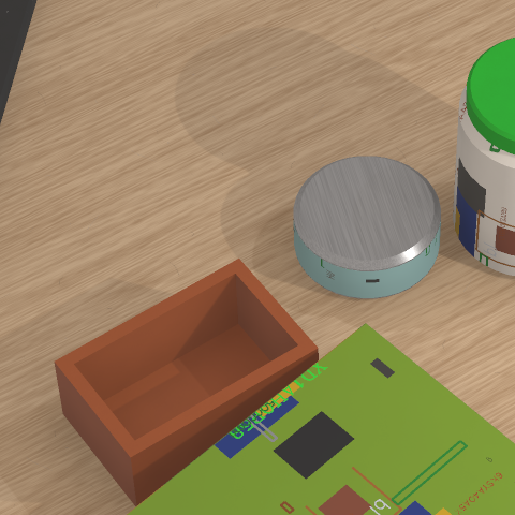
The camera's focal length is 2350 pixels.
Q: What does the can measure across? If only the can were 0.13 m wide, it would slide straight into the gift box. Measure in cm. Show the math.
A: Distance from the camera ≈ 134.1 cm
Endpoints: (294, 227), (440, 227)
Apparent size = 440 − 294 = 146 px
Actual size = distance from the camera × apparent size ÷ focal length = 134.1 × 146 ÷ 2350 = 8.3 cm
